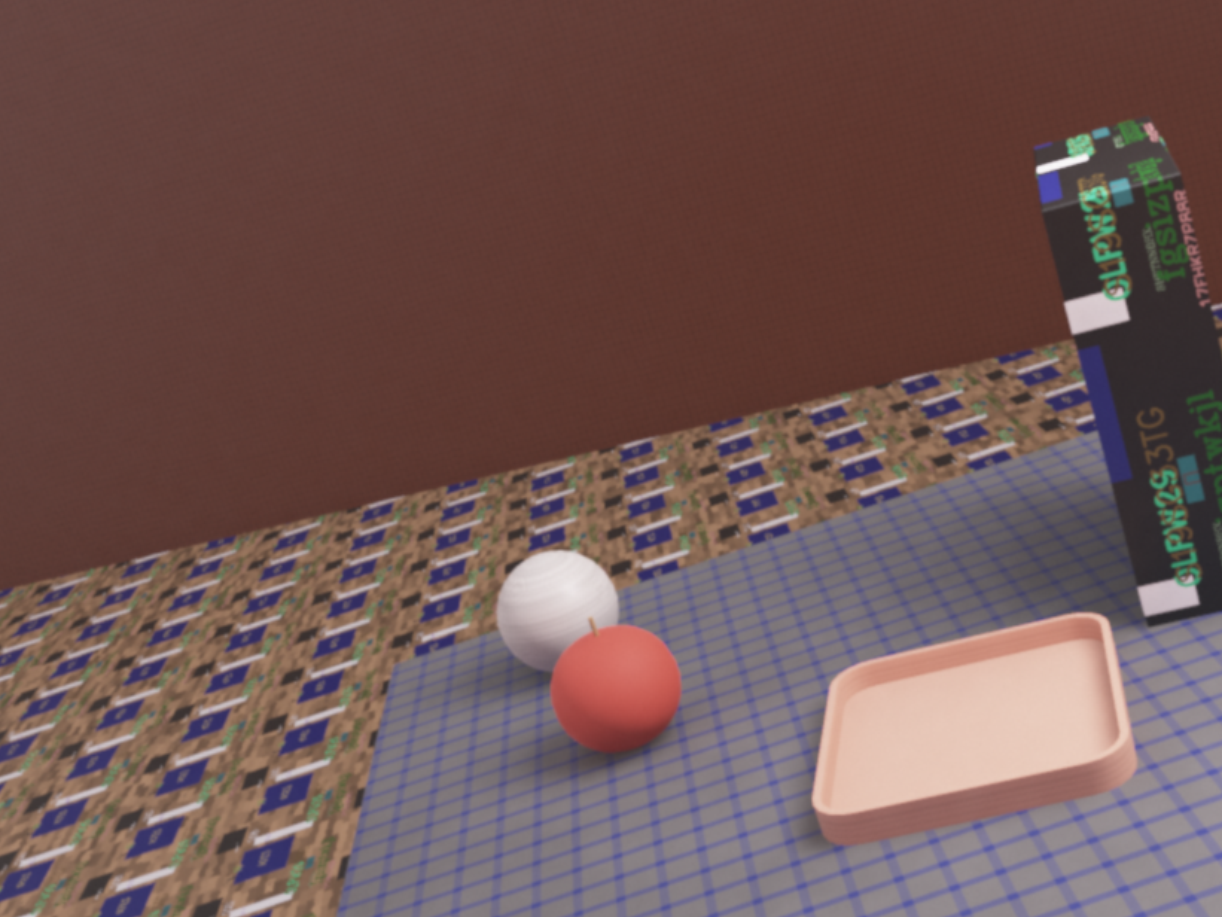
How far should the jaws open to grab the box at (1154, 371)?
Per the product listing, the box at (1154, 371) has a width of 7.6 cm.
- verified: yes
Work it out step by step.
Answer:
Real span = 7.6 cm (from the question)
No estimate is needed, so the answer is 7.6 cm.
